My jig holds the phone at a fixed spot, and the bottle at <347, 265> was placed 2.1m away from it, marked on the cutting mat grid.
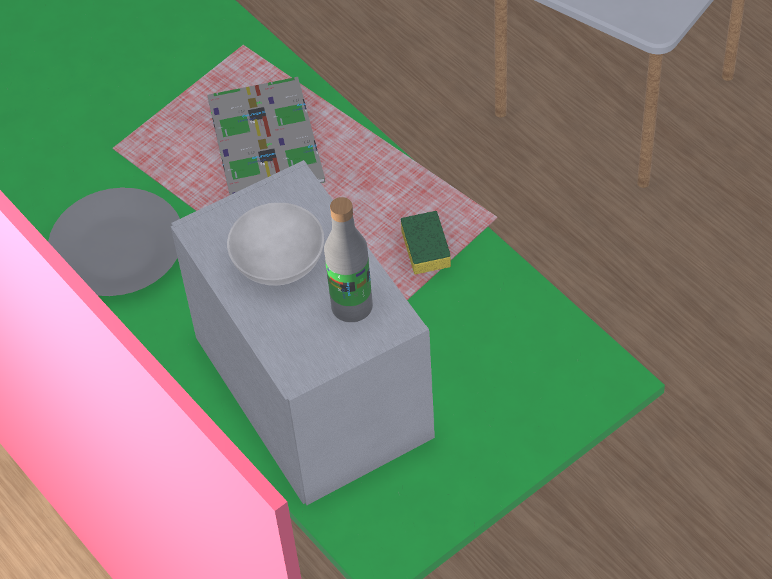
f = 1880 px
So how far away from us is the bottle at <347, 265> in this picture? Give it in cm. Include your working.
Depth ≈ 210.0 cm (from the question)
There's nothing to calculate: the depth is 210.0 cm.
